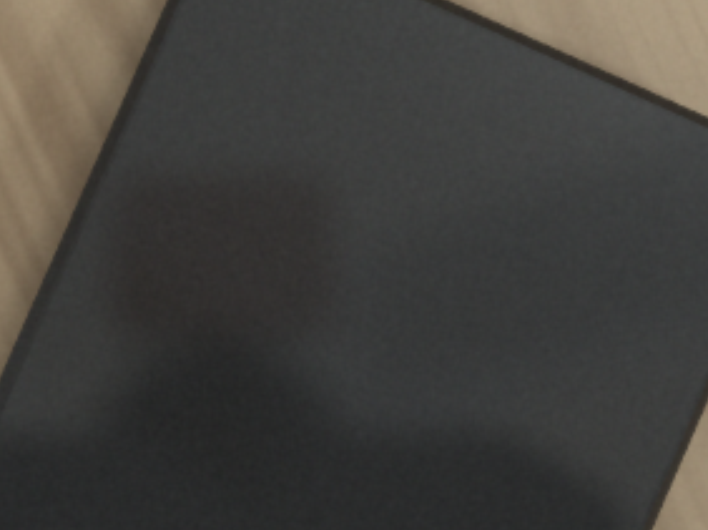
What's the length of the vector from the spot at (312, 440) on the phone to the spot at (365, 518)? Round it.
1 centimeter.
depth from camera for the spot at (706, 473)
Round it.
18 centimeters.
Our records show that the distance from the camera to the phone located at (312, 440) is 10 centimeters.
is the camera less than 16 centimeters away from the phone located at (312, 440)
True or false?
True.
